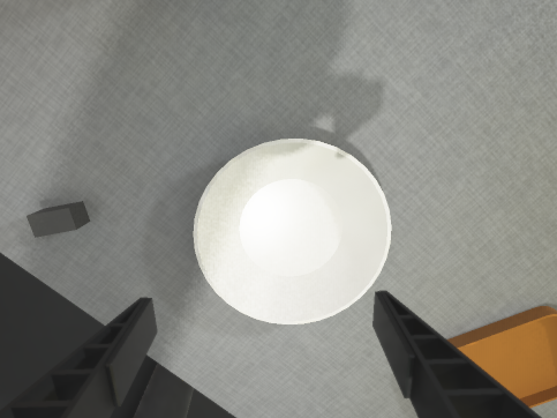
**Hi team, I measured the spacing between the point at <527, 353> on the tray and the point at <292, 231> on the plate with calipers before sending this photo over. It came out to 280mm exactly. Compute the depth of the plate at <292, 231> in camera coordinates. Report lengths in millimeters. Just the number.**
284

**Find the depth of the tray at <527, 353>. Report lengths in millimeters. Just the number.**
335

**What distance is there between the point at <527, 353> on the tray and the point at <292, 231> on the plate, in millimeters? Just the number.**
280

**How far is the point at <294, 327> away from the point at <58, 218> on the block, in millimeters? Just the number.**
232

